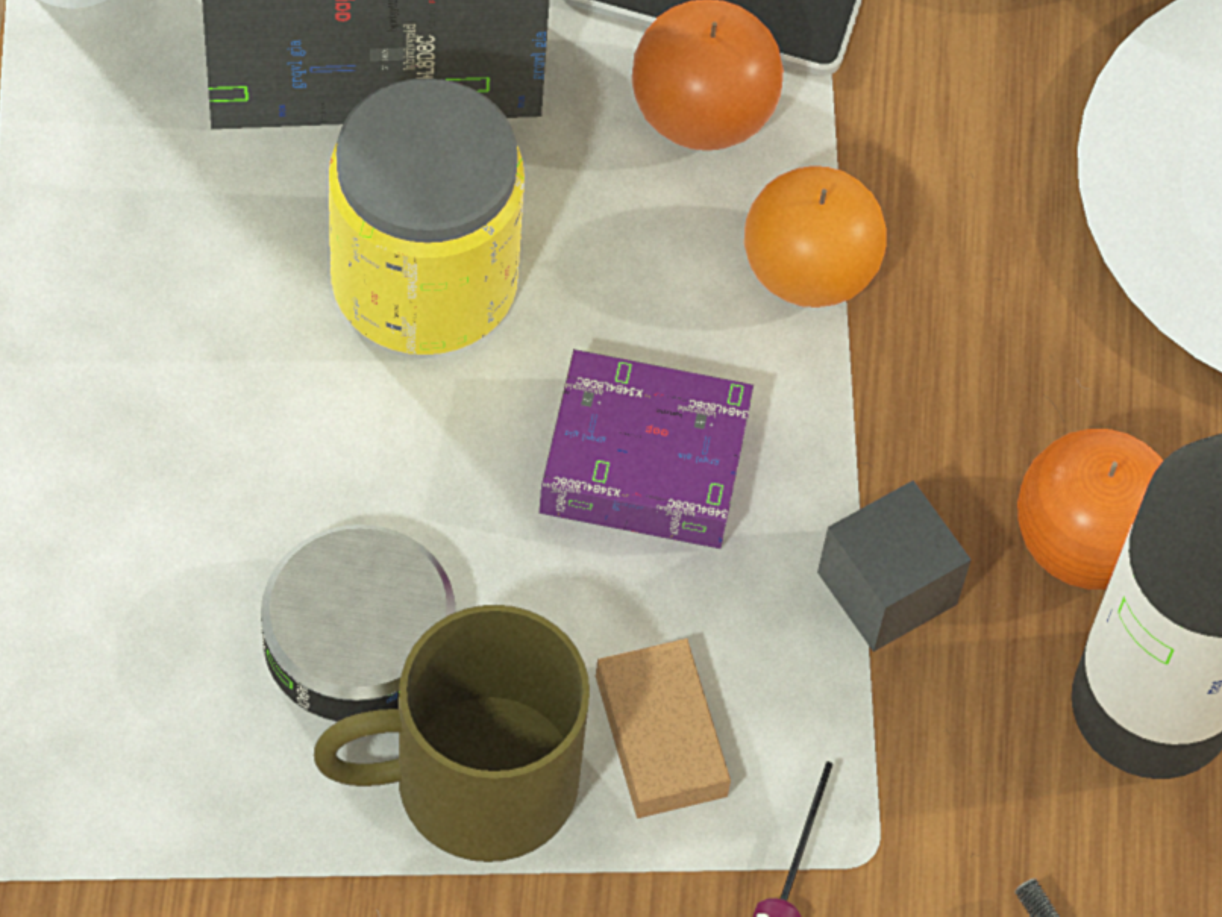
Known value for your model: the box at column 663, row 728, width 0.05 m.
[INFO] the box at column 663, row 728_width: 0.05 m.
